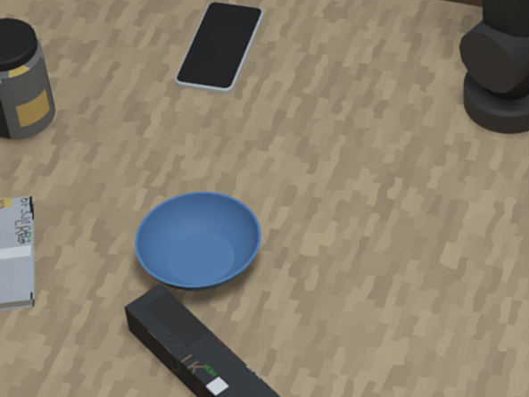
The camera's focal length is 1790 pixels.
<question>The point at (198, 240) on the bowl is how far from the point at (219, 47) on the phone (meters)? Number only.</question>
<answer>0.29</answer>
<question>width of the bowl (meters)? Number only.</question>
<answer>0.13</answer>
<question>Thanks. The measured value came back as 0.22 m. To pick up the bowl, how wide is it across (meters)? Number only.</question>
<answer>0.22</answer>
